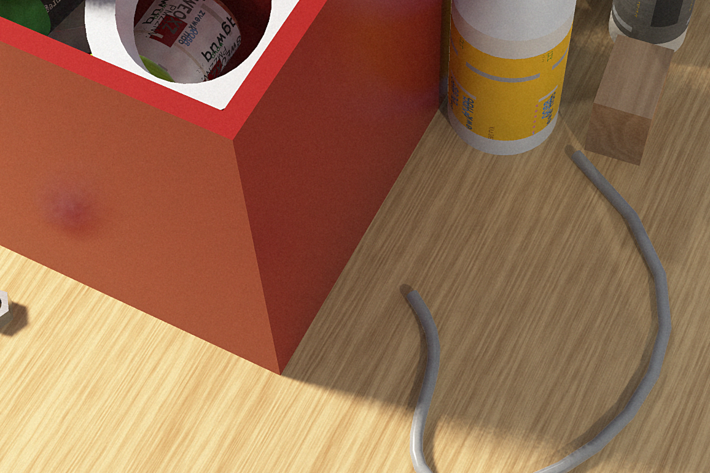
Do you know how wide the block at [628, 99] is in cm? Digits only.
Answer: 3.4
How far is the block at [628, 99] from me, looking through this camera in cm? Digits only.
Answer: 74.6
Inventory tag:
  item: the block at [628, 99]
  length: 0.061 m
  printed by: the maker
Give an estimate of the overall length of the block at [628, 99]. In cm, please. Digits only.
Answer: 6.1
